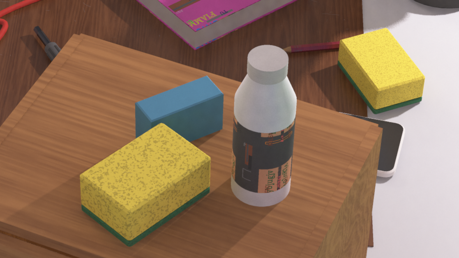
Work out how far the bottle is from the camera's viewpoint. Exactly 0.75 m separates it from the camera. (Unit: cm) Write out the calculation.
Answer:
Distance = 75.0 cm (from the question)
There's nothing to calculate: the depth is 75.0 cm.
